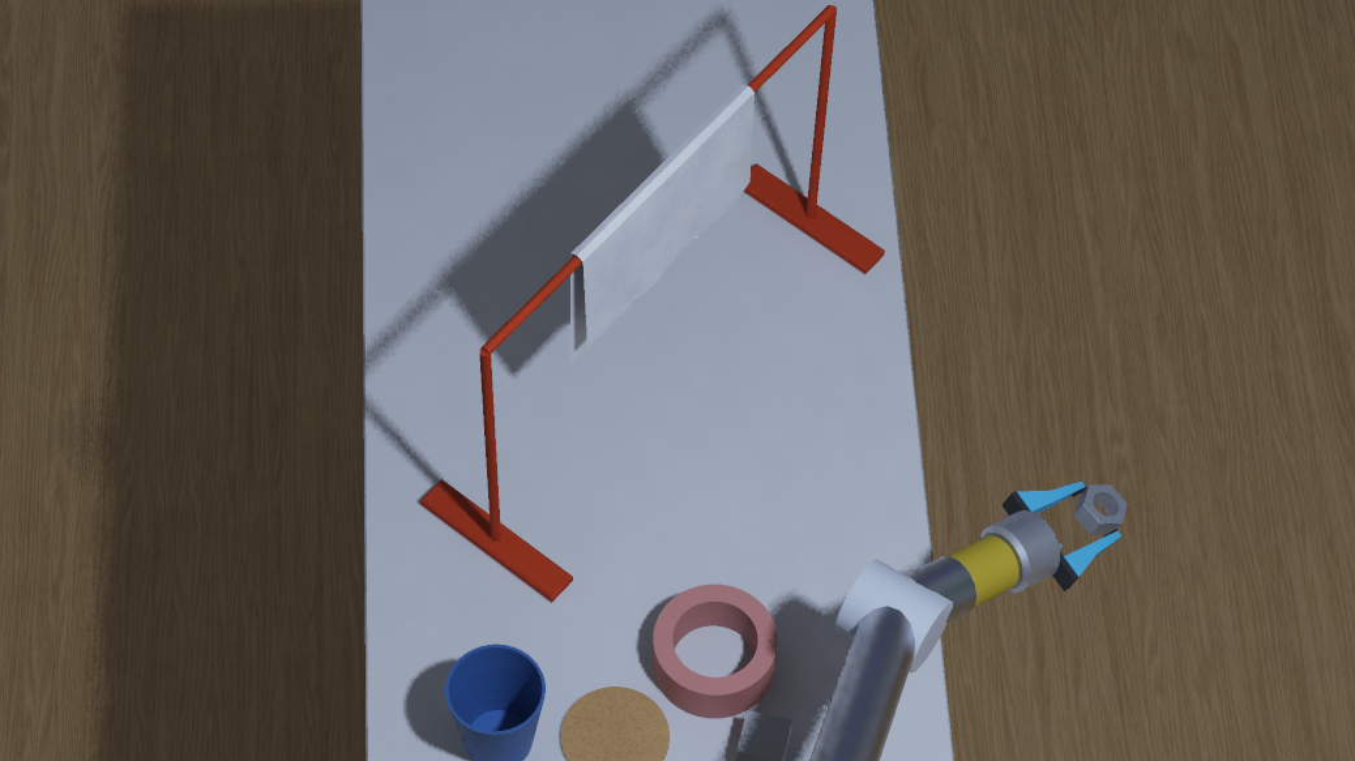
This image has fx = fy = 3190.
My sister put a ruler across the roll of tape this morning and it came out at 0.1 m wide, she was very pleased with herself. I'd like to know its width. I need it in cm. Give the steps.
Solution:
Real size = 10.0 cm (your figure)
There's nothing to calculate: the width is 10.0 cm.
